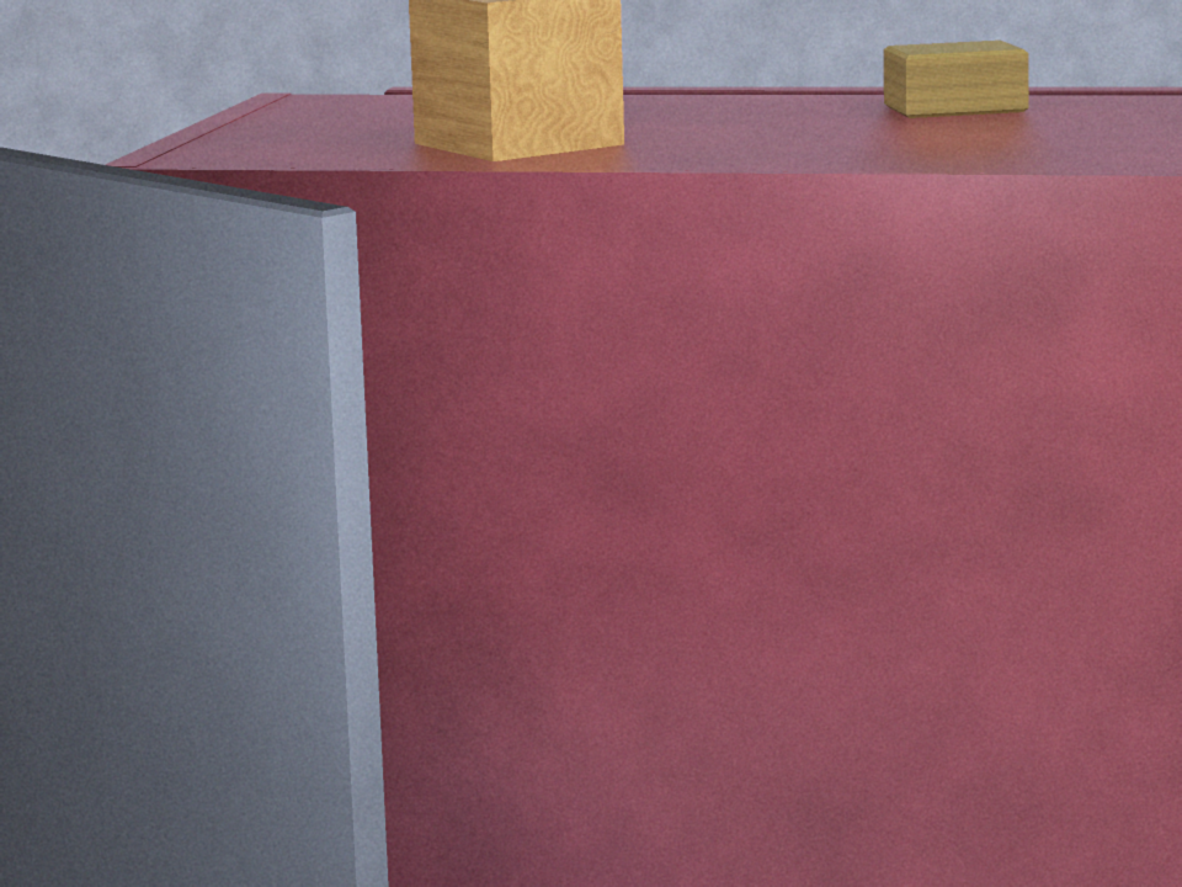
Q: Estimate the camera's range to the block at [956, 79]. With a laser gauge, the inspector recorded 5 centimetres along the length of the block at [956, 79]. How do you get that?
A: True span = 5.0 cm, as given
Endpoints: (884, 82), (1028, 75)
Apparent span = sqrt((1028 - 884)^2 + (82 - 75)^2) = 144 px
Focal length: about 2960 px
Distance from the camera = focal length * true span / apparent span = 2960 * 5.0 / 144 = 102.8 cm
